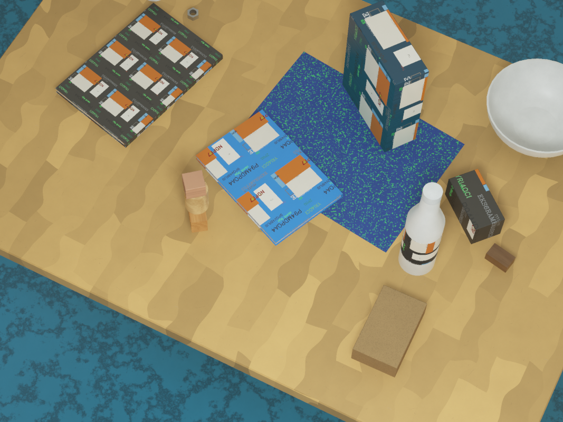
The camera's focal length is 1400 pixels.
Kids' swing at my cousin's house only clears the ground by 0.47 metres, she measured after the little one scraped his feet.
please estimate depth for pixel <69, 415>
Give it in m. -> 3.02 metres
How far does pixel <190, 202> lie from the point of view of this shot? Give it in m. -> 2.25 metres
